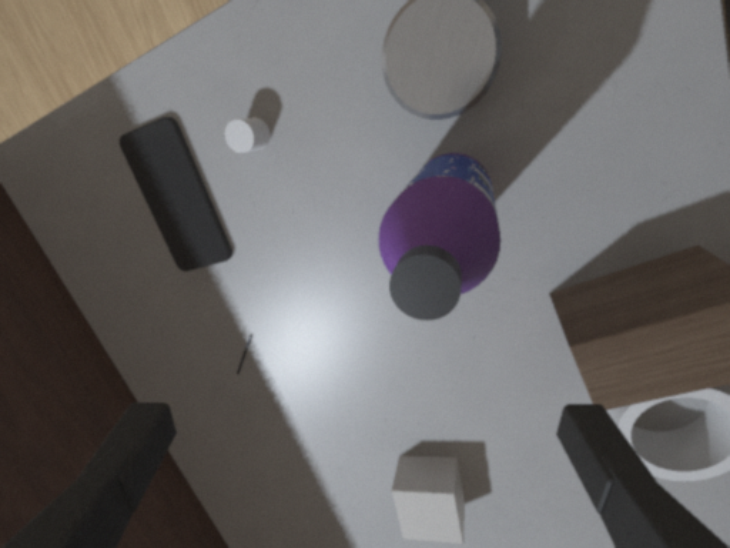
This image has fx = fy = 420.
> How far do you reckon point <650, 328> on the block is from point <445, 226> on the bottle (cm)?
17.7 cm.
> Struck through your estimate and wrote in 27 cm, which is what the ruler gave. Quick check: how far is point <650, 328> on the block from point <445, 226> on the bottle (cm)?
27 cm.
